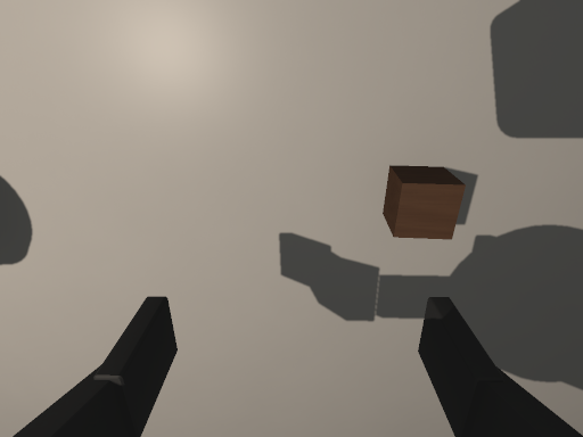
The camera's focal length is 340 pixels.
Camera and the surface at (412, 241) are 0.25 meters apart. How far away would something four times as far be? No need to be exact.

1 meter.

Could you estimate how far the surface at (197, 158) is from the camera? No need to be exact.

0.23 meters.

